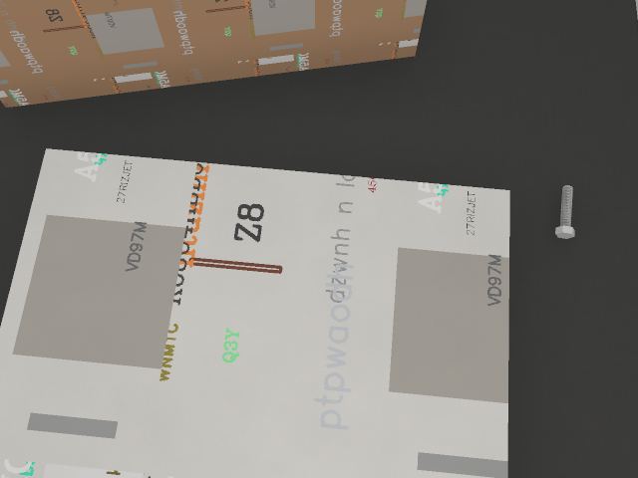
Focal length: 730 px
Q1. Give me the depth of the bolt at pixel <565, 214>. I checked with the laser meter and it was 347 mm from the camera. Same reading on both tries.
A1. According to the information above, 347 mm.

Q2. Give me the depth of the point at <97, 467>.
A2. 295 mm from the camera.

